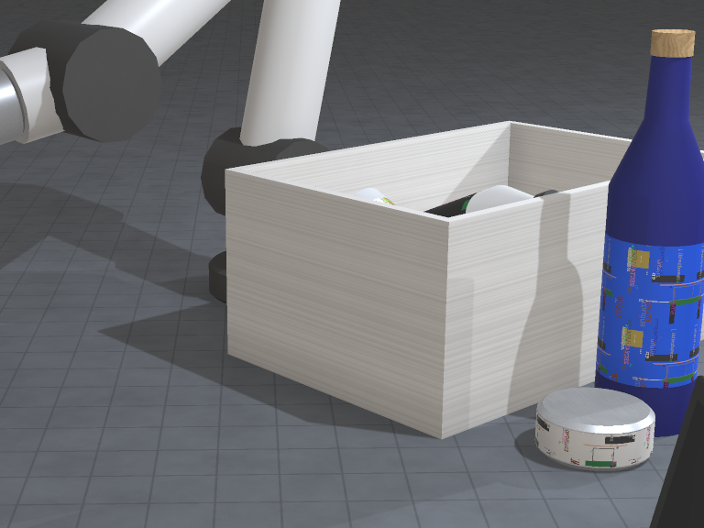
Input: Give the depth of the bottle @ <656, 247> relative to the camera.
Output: 38 in
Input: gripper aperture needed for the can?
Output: 3 in
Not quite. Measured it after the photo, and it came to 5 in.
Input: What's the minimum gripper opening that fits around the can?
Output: 5 in
